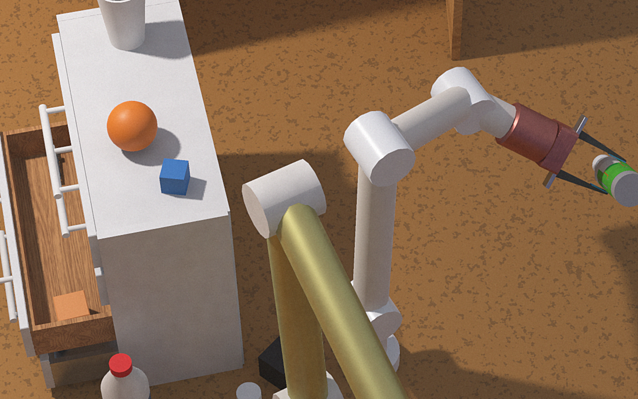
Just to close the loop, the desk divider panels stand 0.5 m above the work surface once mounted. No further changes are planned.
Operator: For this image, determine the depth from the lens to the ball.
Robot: I'd estimate 2.4 m.
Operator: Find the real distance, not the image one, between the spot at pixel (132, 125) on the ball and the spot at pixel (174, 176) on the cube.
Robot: approx 0.09 m
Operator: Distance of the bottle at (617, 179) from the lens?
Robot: Roughly 2.56 m from the viewpoint.
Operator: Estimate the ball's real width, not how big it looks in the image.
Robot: I'd put it at 0.07 m.
